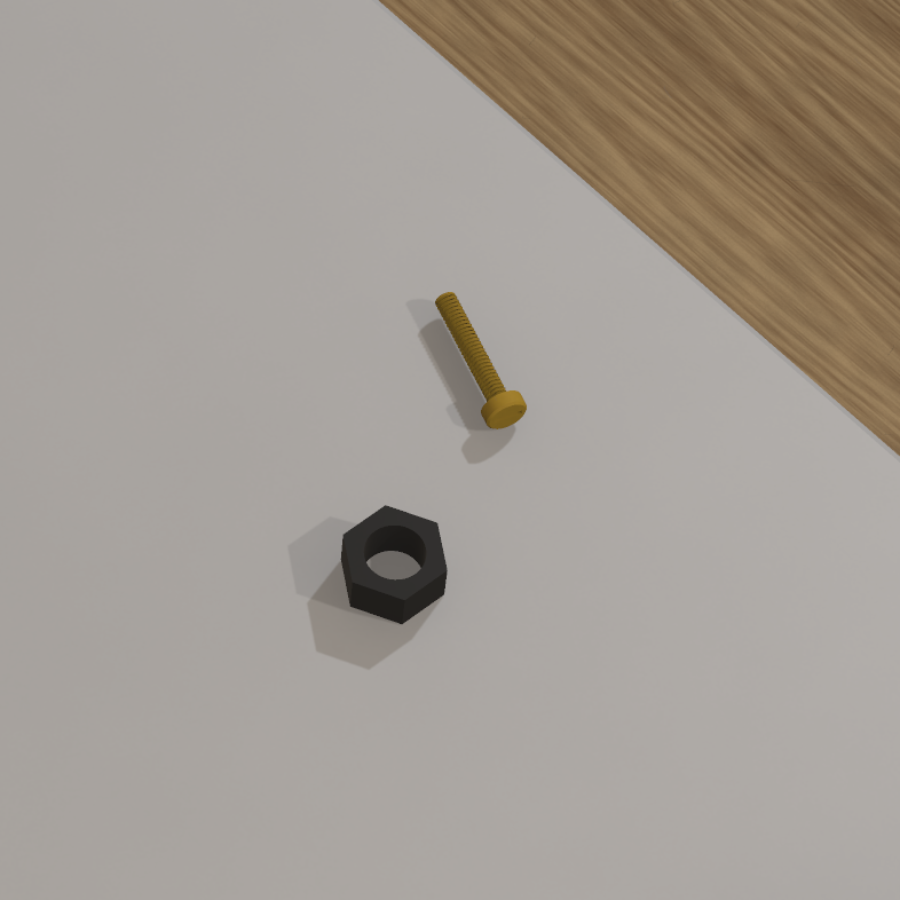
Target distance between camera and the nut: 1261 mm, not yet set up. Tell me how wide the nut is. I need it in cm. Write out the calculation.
Depth ~ 75.3 cm
Edge pixels: (343, 574), (443, 554)
Span in the image = sqrt((443 - 343)**2 + (574 - 554)**2) = 102 px
Focal length ~ 4540 px
True span = depth * span in the image / focal length = 75.3 * 102 / 4540 = 1.7 cm
